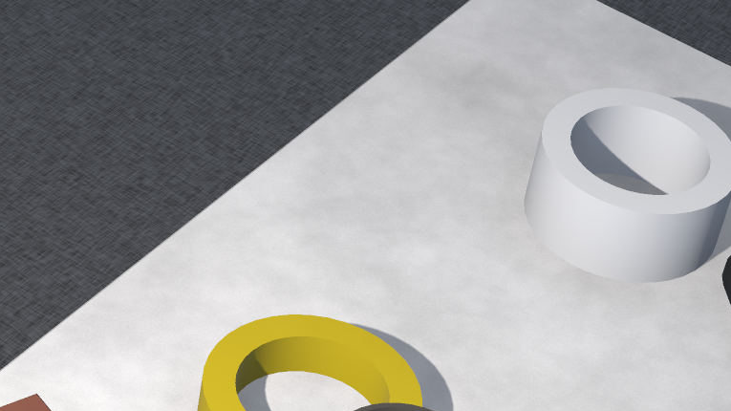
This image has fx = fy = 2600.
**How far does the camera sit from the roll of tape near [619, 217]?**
1.36 metres

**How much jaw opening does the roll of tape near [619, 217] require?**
0.1 metres

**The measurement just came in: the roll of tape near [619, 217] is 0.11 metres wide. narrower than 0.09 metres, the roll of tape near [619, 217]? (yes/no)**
No

